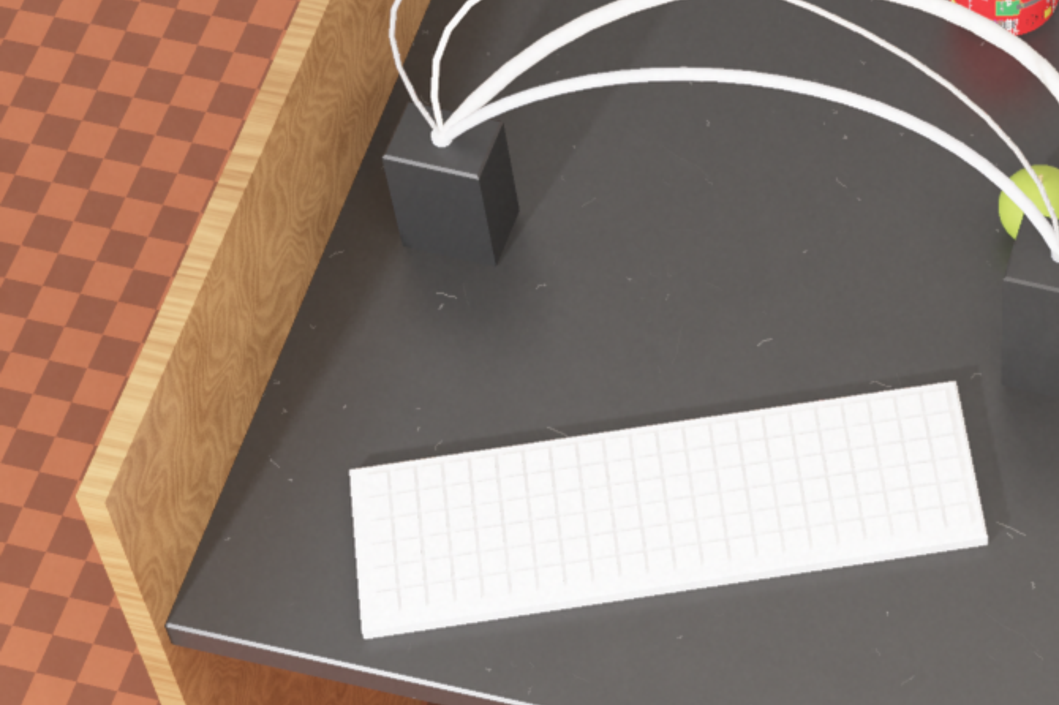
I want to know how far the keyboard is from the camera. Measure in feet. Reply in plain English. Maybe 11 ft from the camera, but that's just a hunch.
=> The z-distance from the camera to the keyboard is 7.9 ft.
